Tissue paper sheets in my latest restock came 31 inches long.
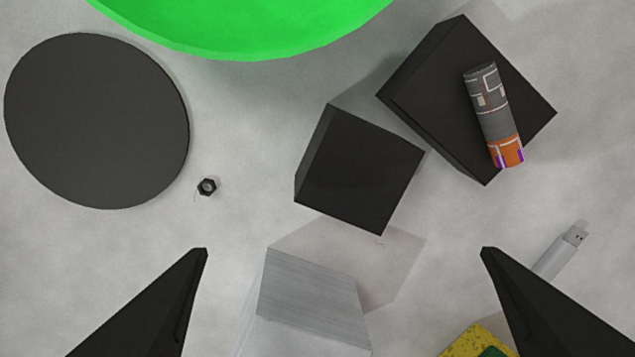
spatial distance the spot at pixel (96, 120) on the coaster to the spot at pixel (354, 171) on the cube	5.9 inches.
